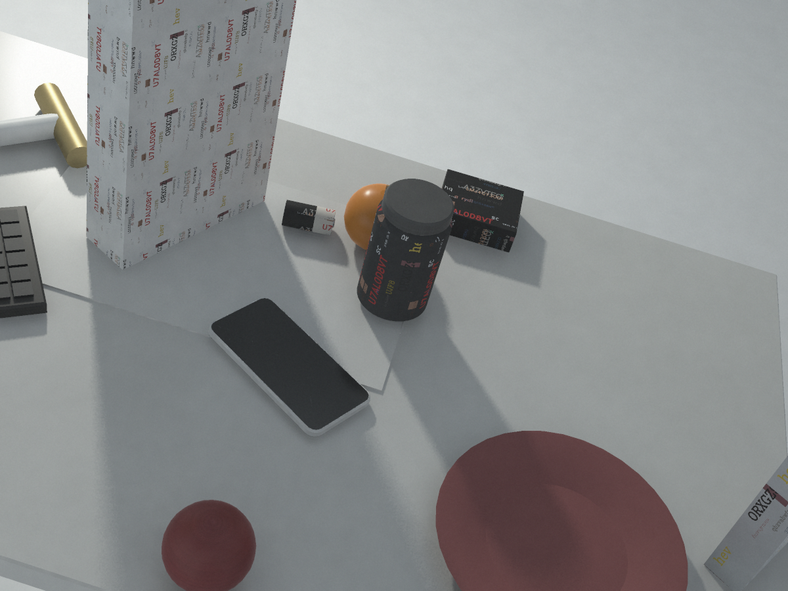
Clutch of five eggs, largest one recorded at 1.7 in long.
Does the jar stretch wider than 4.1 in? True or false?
false
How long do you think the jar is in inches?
5.3 in
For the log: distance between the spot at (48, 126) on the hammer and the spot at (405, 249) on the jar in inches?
15.8 in
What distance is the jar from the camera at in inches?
36.7 in
